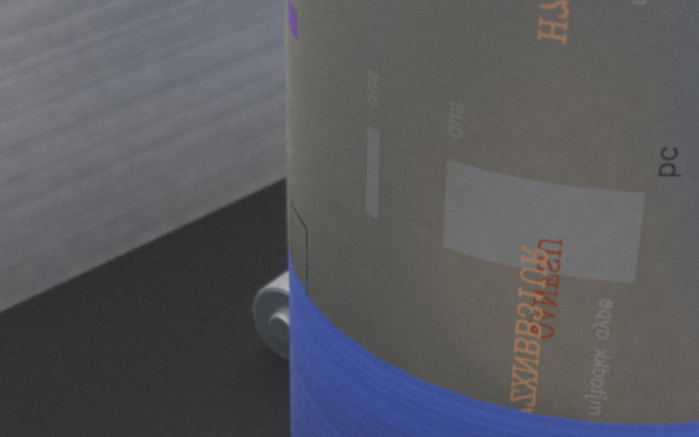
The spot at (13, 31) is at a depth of 0.27 m.
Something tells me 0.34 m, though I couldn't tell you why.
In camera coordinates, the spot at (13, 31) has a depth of 0.27 m.
